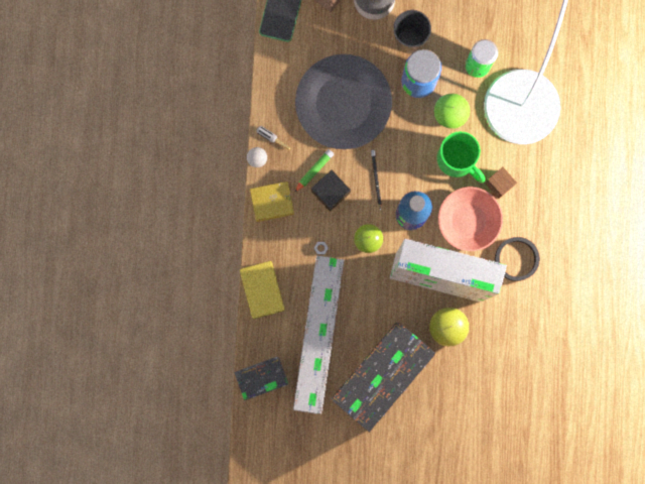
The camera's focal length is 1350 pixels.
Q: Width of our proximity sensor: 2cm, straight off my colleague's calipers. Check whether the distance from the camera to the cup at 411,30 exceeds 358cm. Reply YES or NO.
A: NO
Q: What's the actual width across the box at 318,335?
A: 5cm
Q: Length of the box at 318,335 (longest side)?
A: 30cm
